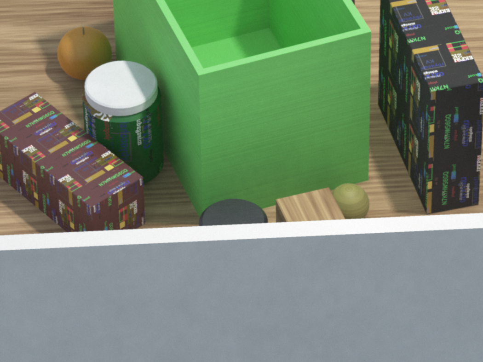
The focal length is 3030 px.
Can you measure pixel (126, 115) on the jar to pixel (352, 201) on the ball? 0.27 m.
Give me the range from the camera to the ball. 3.37 m.
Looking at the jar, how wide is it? 0.09 m.
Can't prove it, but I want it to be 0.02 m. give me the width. 0.09 m.
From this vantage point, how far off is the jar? 3.36 m.
